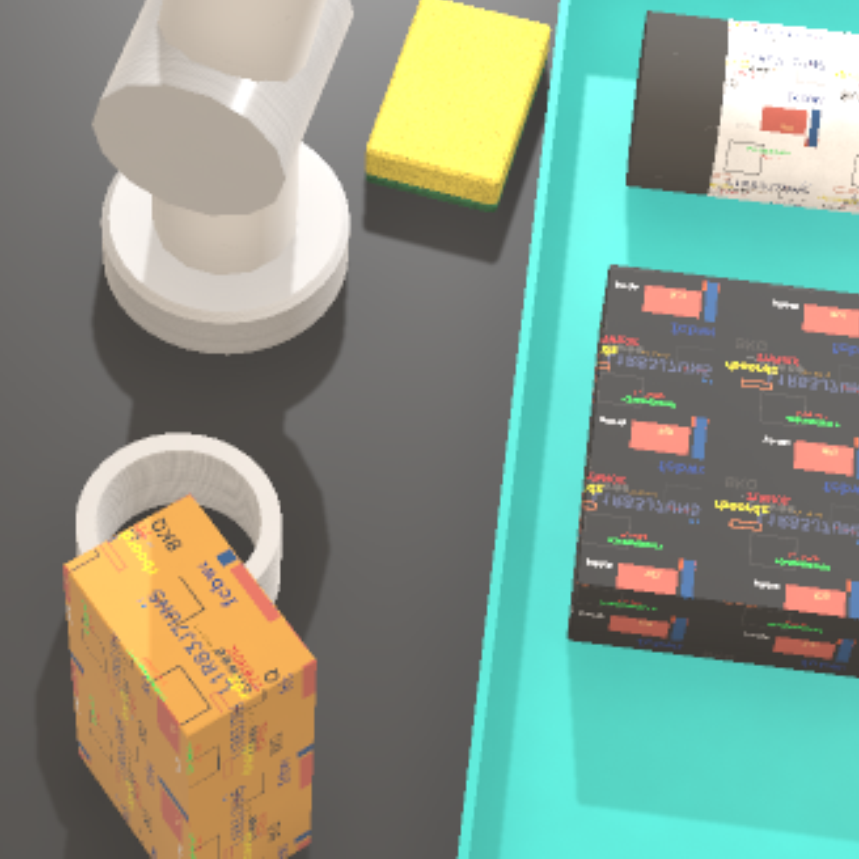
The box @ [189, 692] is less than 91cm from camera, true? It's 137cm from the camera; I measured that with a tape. No.
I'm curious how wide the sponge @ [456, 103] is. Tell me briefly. 7cm wide.
